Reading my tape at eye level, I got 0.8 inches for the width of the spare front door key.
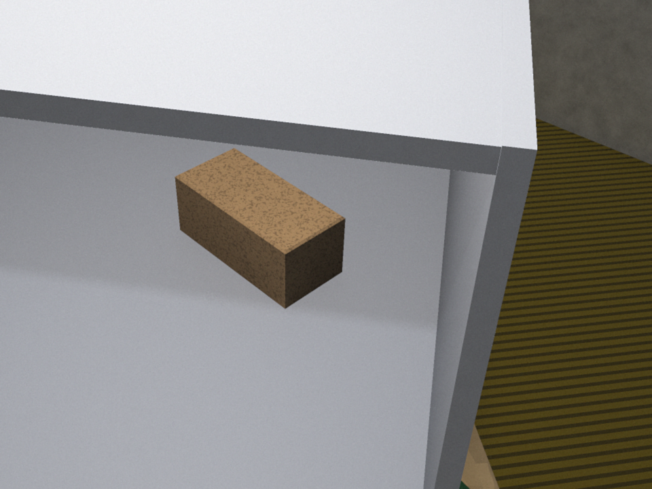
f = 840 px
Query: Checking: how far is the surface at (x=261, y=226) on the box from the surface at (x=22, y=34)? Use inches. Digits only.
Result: 6
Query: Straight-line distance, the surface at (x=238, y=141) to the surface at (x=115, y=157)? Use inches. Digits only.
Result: 9
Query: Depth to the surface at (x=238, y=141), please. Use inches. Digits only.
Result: 6
